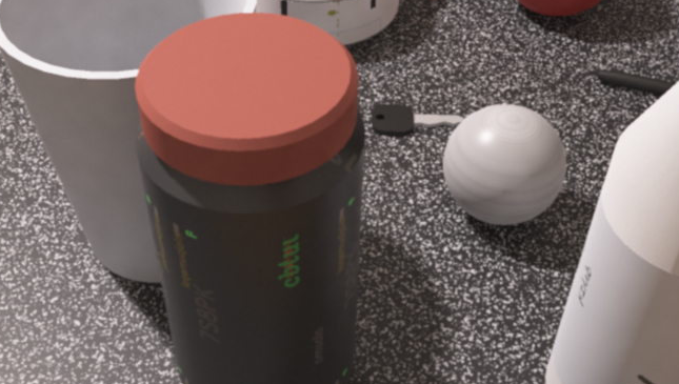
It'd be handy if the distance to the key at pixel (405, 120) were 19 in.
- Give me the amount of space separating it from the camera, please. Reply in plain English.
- The key at pixel (405, 120) is at a depth of 15.9 in.
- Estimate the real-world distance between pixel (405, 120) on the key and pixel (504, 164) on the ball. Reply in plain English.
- The Euclidean distance from pixel (405, 120) on the key to pixel (504, 164) on the ball measures 3.2 in.
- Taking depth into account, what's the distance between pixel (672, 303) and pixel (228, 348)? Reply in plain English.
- Between pixel (672, 303) and pixel (228, 348), the distance is 4.8 in.
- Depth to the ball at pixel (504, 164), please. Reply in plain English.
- The depth at the ball at pixel (504, 164) is 13 in.
